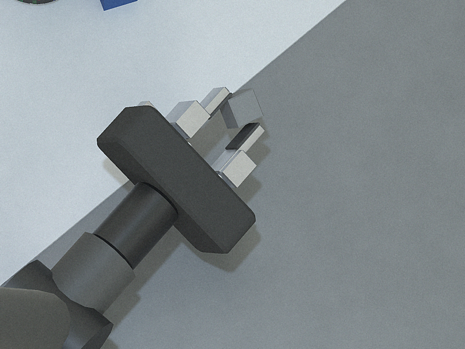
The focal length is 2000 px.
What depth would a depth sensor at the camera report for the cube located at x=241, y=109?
Approximately 4.9 ft
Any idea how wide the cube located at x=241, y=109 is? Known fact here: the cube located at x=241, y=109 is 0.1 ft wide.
0.1 ft
